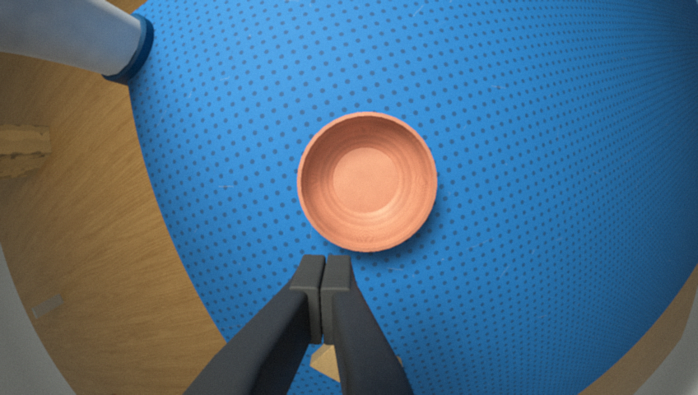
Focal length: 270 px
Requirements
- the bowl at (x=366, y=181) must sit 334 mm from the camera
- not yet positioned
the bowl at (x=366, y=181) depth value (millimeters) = 240
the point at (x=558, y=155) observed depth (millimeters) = 239
